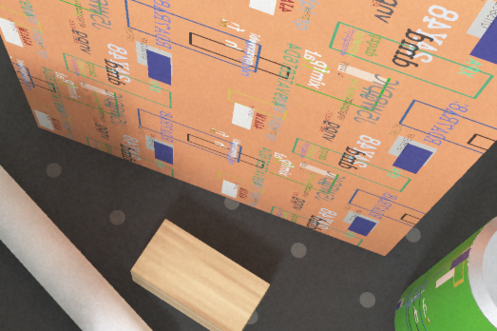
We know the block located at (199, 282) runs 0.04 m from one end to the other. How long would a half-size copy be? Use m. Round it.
0.02 m
